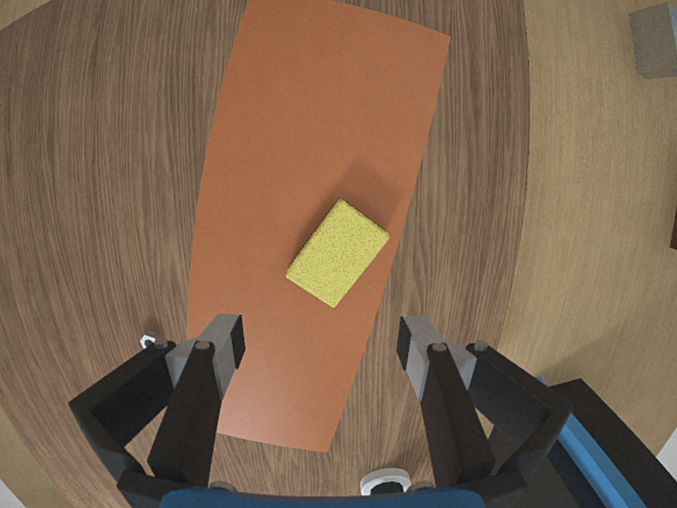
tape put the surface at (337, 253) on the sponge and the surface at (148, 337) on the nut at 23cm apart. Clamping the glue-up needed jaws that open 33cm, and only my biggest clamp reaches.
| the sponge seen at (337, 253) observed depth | 27cm |
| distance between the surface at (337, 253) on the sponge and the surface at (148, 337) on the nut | 23cm |
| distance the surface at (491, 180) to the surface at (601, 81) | 111cm |
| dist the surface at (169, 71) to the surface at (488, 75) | 31cm |
